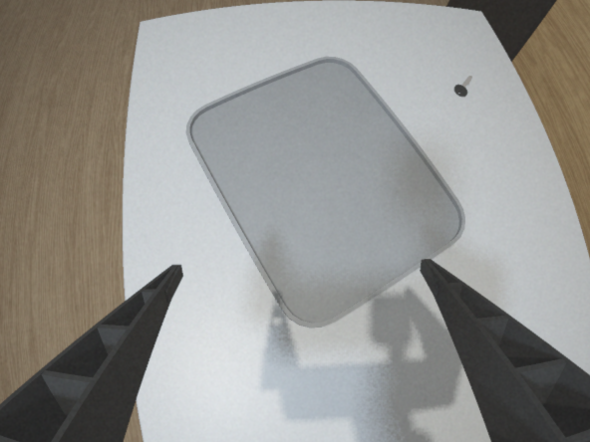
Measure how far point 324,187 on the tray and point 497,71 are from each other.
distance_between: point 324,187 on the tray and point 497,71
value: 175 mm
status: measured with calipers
175 mm
